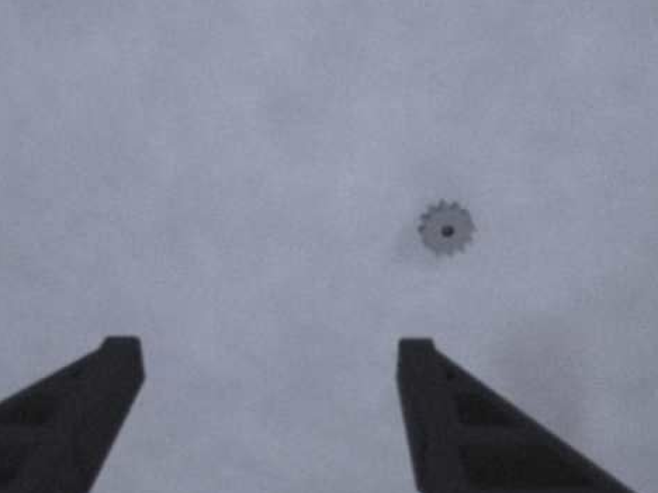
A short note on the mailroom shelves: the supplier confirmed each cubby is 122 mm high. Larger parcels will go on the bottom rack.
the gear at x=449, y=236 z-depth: 404 mm
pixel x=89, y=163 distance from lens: 400 mm
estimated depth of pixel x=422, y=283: 433 mm
